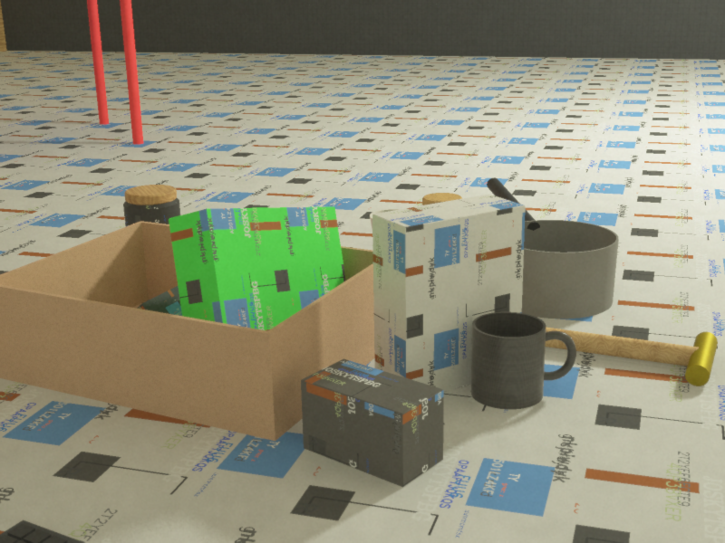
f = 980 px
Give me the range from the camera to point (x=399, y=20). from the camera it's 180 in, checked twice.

180 in

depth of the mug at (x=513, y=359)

Around 40.8 in

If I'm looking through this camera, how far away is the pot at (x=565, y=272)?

Around 50.7 in

